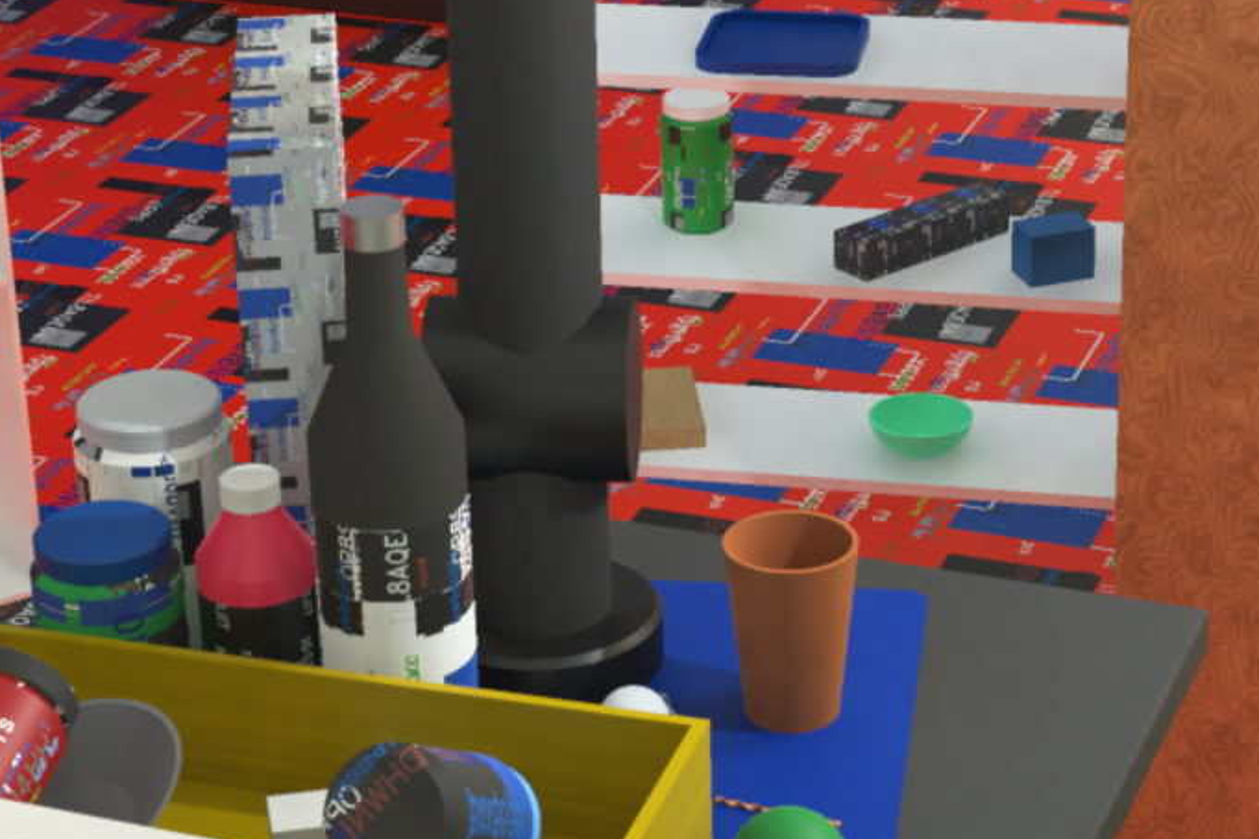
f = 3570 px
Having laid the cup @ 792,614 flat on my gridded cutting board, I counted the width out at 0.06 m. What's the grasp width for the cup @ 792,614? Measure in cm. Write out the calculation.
Real size ≈ 6.0 cm (as stated)
There's nothing to calculate: the width is 6.0 cm.
